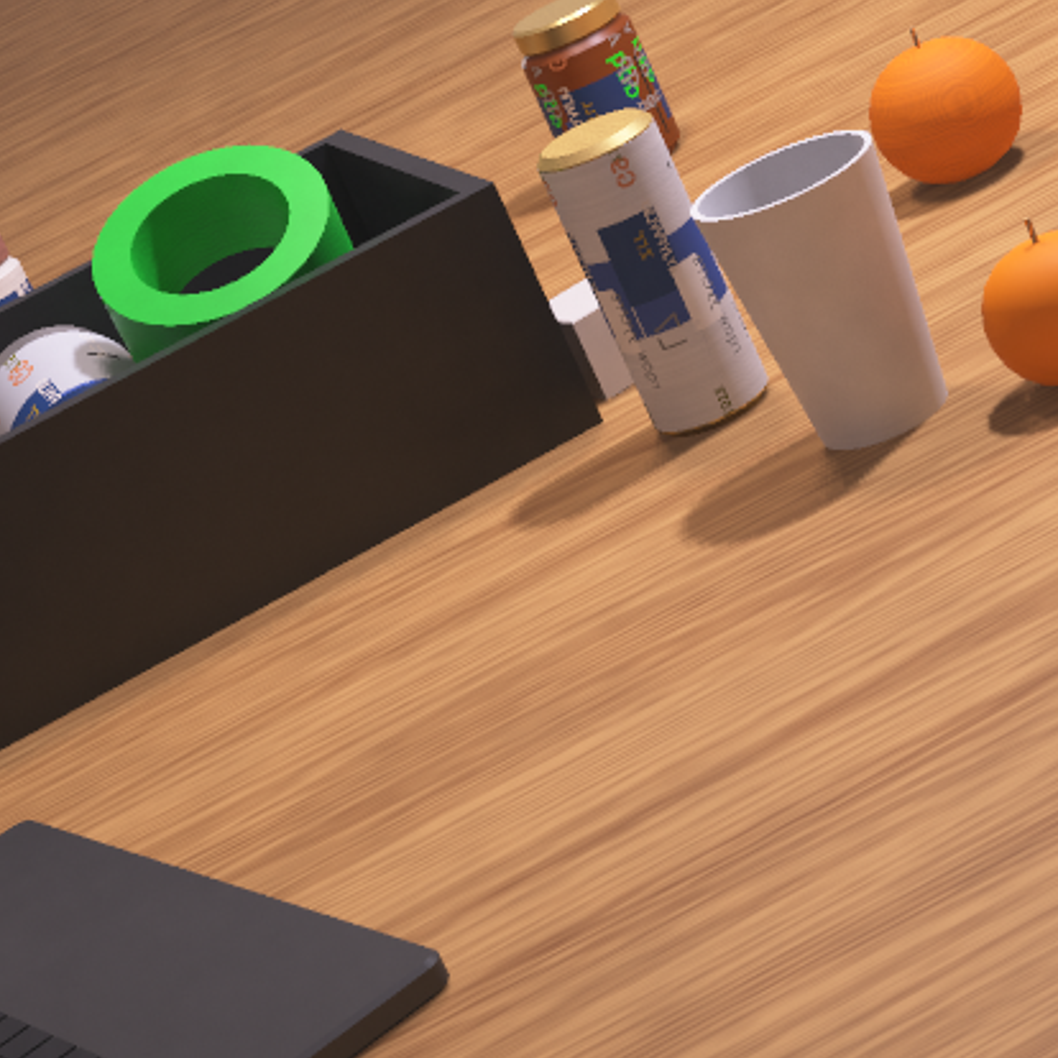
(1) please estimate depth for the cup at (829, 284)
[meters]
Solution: It's about 1.34m away.
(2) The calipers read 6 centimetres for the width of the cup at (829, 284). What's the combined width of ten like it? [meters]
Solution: Going by the figure you gave, it's 0.6m.
